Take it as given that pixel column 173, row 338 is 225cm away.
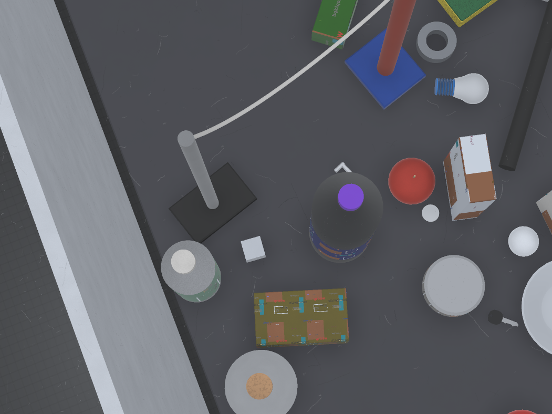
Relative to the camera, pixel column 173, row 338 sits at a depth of 225cm.
